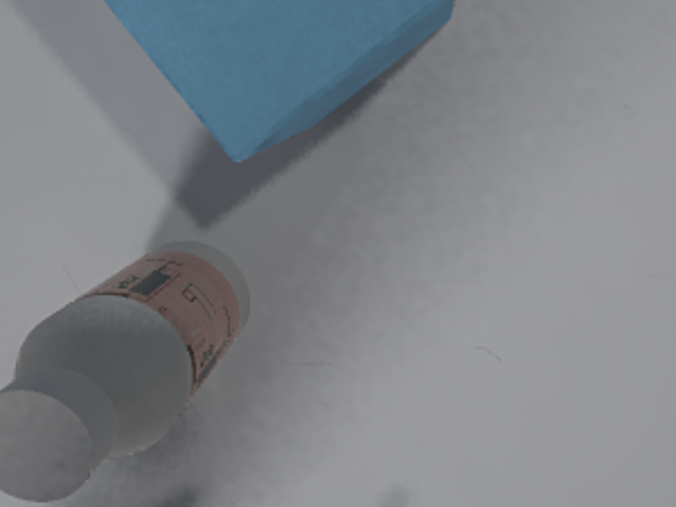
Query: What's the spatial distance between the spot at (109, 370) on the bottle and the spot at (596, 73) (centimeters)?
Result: 18.2 cm
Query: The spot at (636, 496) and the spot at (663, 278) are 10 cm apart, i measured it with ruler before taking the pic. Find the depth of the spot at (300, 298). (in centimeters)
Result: 28.3 cm
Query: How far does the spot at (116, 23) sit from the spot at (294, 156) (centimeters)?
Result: 8 cm
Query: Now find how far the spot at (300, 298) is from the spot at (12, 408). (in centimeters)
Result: 12.3 cm
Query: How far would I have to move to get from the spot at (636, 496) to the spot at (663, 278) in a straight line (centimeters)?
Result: 10 cm
